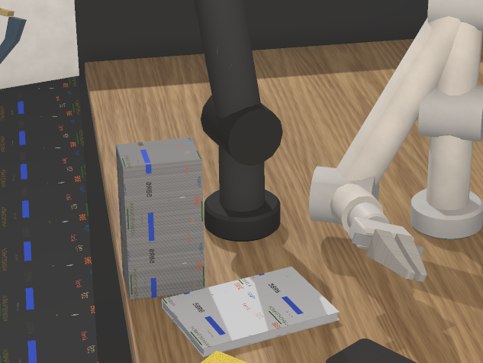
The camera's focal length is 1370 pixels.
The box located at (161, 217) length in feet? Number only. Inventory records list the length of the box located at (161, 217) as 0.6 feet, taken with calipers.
0.6
